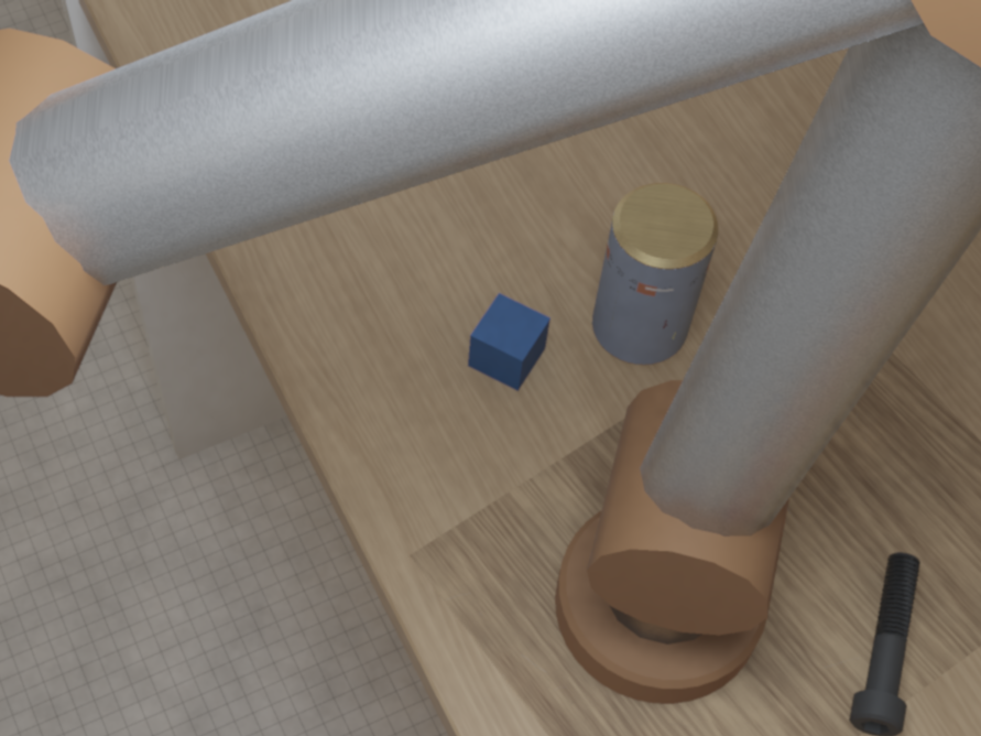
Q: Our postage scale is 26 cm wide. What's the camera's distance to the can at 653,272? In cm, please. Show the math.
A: True span ~ 6.3 cm
Edge pixels: (603, 263), (702, 285)
Span in the image = sqrt((702 - 603)**2 + (285 - 263)**2) = 101 px
Focal length ~ 1580 px
Depth = focal length * true span / span in the image = 1580 * 6.3 / 101 = 98.6 cm
